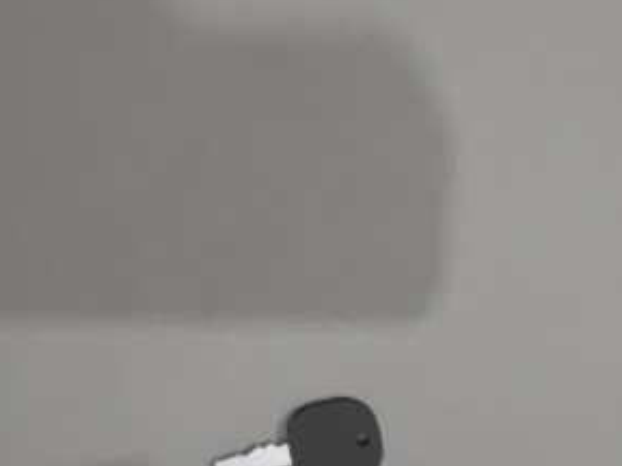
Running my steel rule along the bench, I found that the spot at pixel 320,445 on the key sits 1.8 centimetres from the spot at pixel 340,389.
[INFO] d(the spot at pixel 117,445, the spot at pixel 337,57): 13 centimetres
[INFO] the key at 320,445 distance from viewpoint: 17.2 centimetres
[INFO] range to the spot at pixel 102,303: 16.5 centimetres
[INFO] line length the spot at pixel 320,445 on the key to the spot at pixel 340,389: 1.8 centimetres
